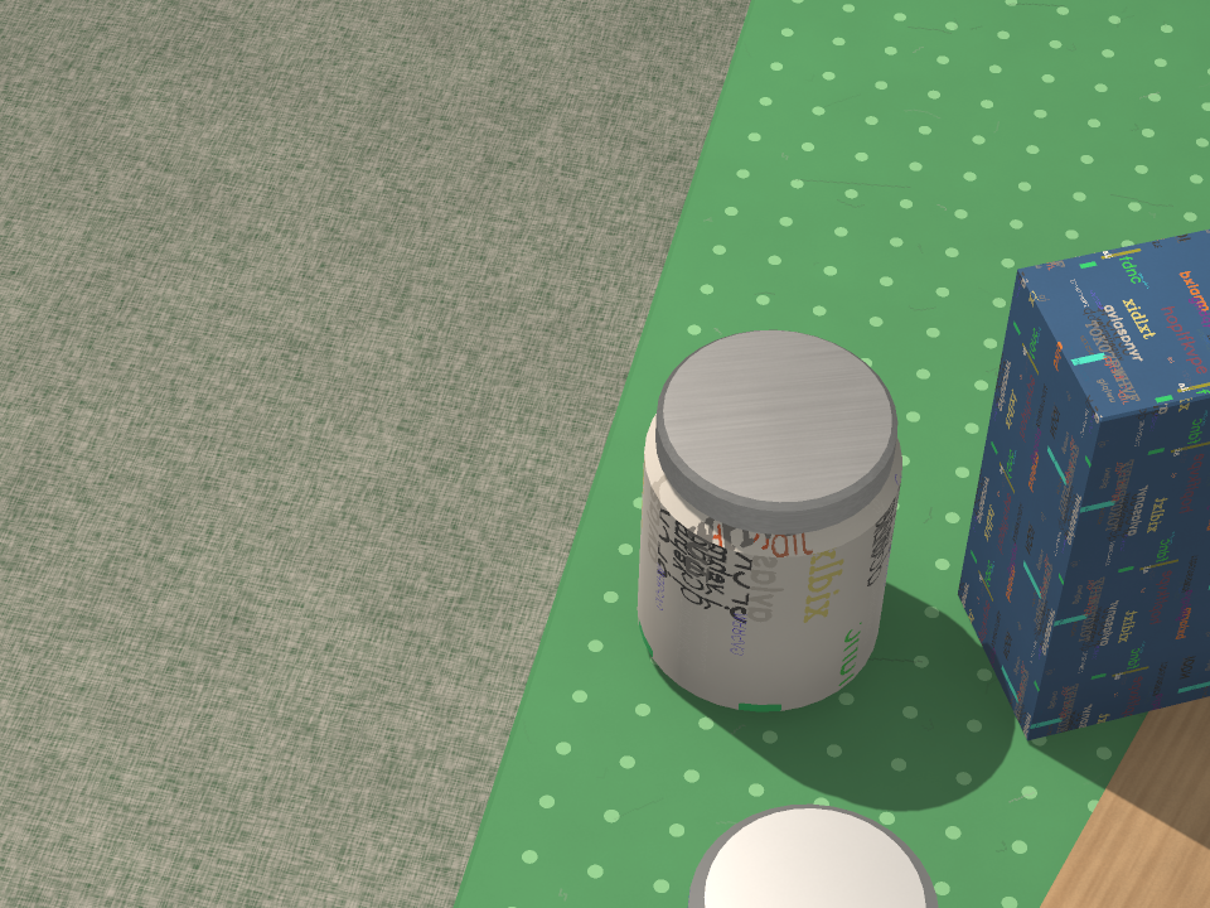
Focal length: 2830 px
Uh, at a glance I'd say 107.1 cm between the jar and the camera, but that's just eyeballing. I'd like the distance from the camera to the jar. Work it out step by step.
Actual size: about 7.9 cm
Edges: (641, 505), (891, 536)
Apparent size = sqrt((891 - 641)^2 + (536 - 505)^2) = 252 px
Distance = focal length * actual size / apparent size = 2830 * 7.9 / 252 = 88.7 cm
